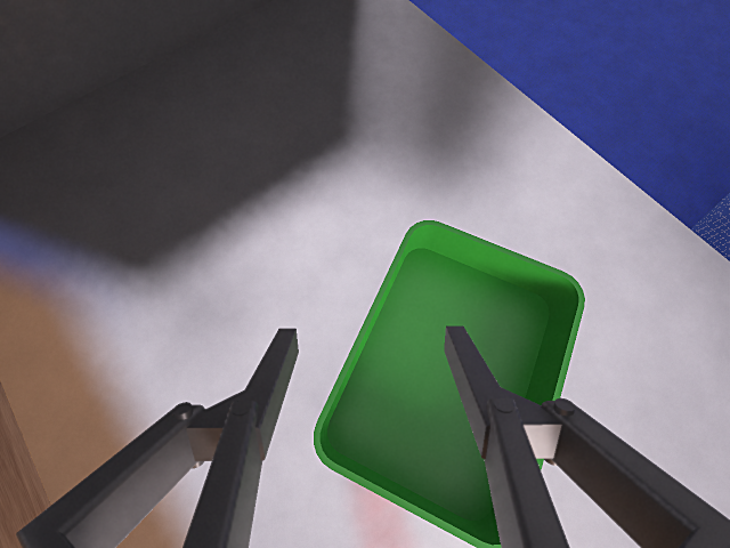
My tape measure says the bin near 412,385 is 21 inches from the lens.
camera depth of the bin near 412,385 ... 21 inches
